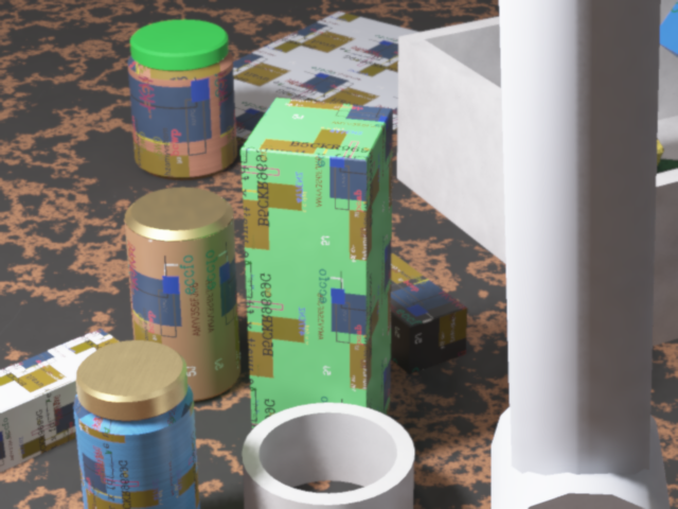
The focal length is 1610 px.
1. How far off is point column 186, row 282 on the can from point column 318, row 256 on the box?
0.116 metres
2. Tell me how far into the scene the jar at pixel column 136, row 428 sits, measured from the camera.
0.808 metres
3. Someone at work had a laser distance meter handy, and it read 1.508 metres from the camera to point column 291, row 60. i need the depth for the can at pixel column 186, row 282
0.965 metres
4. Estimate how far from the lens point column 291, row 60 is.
1.508 metres
